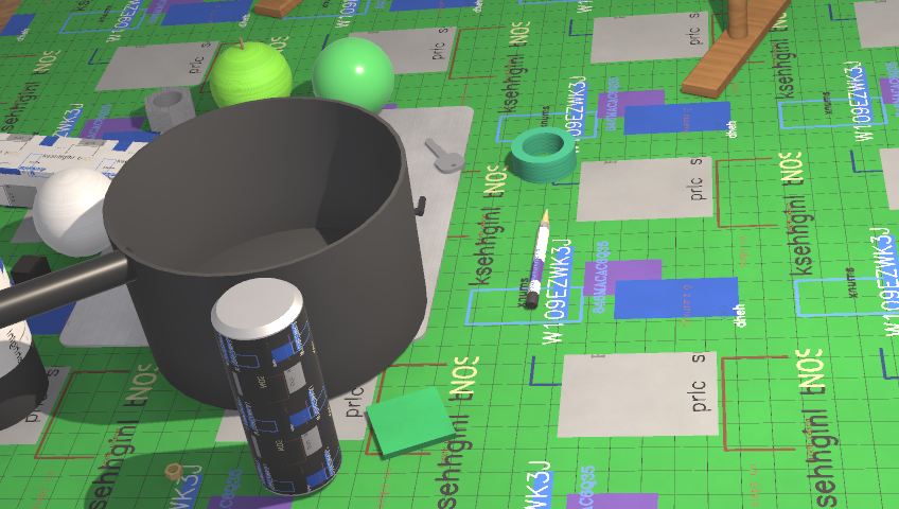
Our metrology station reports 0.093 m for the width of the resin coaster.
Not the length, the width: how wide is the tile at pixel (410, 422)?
0.047 m

